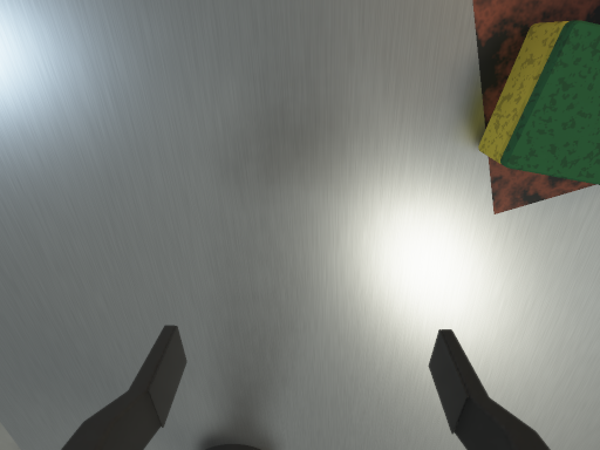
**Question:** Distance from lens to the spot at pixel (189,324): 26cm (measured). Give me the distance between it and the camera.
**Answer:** The camera is 26cm from the spot at pixel (189,324).

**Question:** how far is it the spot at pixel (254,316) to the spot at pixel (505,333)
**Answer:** I get 19.4cm.

